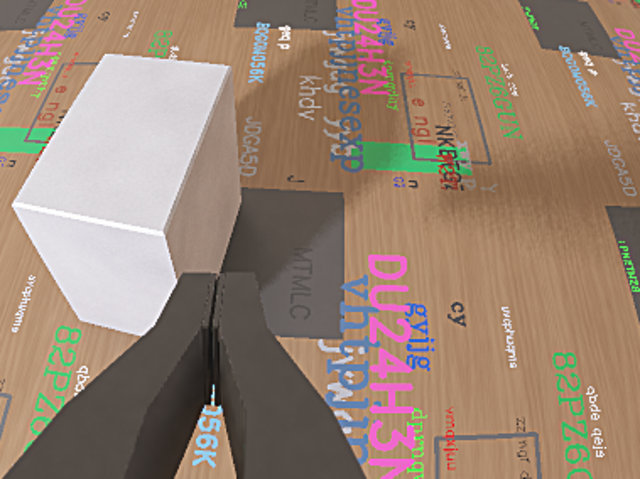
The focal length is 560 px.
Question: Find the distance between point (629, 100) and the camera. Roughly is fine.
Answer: 31 centimeters

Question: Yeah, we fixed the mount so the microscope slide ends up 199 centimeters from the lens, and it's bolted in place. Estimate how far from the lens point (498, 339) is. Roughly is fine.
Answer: 22 centimeters

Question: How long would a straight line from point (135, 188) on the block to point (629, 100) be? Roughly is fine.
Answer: 30 centimeters

